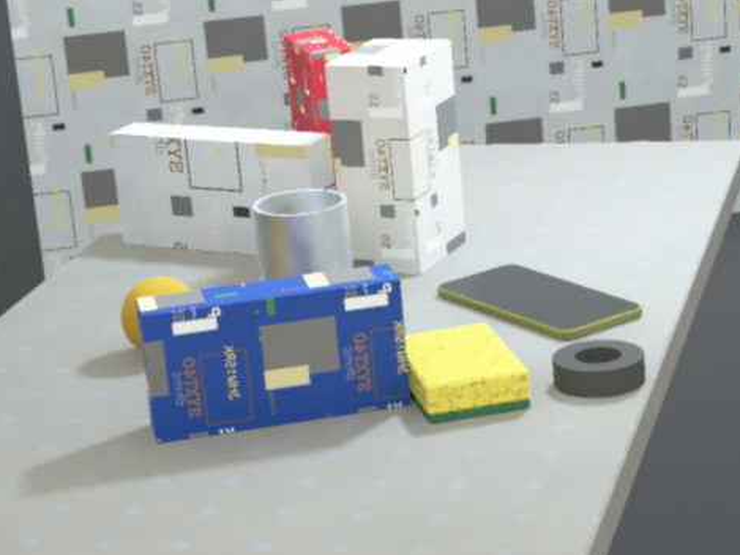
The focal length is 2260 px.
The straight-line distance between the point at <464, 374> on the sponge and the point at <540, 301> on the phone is 0.2 metres.
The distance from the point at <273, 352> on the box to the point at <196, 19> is 3.23 metres.
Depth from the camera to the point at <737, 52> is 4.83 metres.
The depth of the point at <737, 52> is 4.83 metres.
